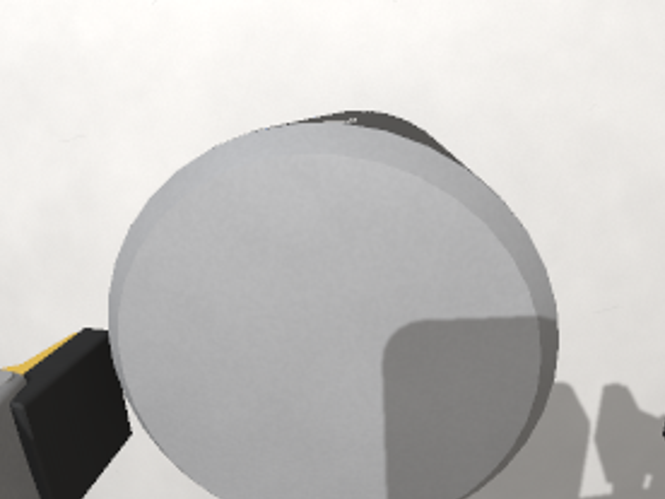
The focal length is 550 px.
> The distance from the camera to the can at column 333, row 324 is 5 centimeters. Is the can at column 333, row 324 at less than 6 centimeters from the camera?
yes
